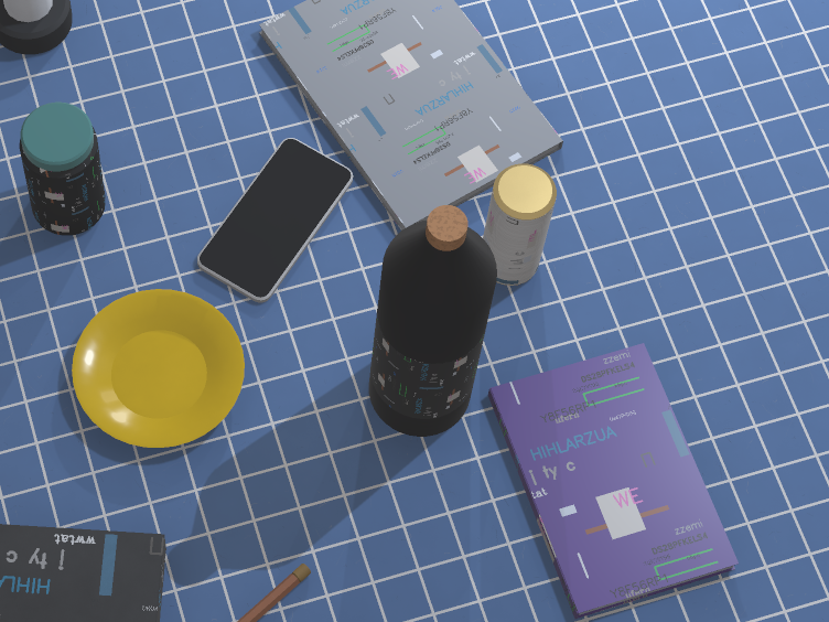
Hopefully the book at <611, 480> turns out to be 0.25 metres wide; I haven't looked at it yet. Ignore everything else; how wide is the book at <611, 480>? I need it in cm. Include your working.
Depth ~ 178.9 cm
Opposite edges: (532, 509), (688, 449)
Apparent span = sqrt((688 - 532)**2 + (509 - 449)**2) = 167 px
Focal length ~ 2140 px
Physical span = depth * apparent span / focal length = 178.9 * 167 / 2140 = 14.0 cm
